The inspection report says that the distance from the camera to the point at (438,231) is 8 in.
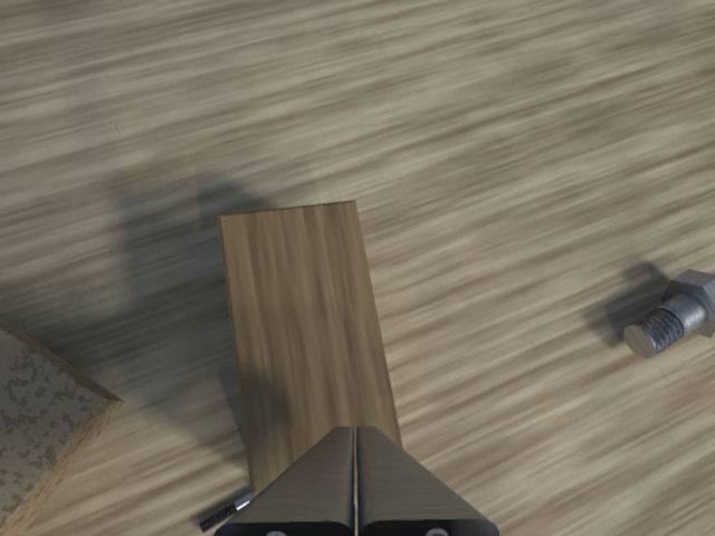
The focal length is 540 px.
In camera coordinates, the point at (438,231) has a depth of 8 in.
